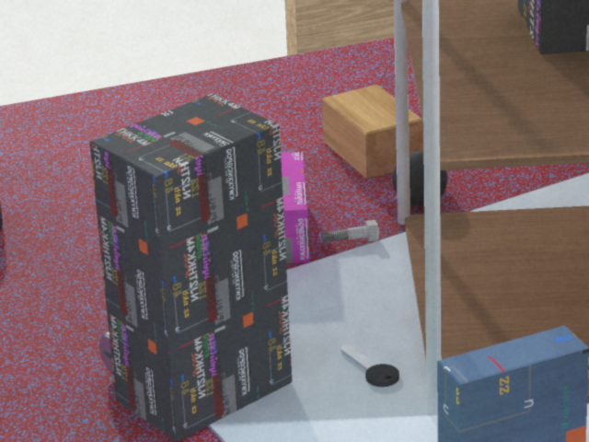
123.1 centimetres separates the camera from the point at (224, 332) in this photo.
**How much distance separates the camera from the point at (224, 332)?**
123.1 centimetres

